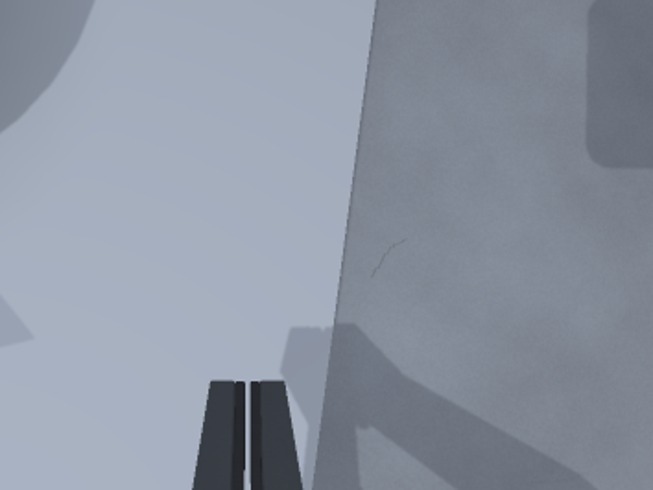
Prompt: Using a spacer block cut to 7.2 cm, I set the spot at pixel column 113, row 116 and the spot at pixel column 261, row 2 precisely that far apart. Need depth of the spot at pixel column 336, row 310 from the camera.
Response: 30 cm.

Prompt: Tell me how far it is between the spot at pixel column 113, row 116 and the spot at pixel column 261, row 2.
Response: 7.2 cm.

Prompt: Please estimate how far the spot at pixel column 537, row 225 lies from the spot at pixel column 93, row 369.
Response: 17.1 cm.

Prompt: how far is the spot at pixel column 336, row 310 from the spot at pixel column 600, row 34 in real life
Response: 15.8 cm.

